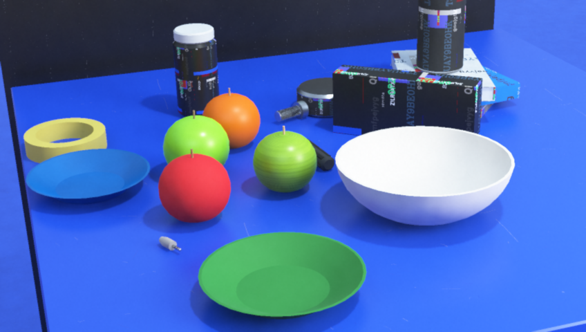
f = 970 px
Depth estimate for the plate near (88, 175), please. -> 47.4 in
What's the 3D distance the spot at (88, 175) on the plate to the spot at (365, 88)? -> 14.8 in
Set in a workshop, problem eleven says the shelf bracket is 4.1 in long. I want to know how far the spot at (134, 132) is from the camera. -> 52.9 in
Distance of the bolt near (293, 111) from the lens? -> 53.4 in
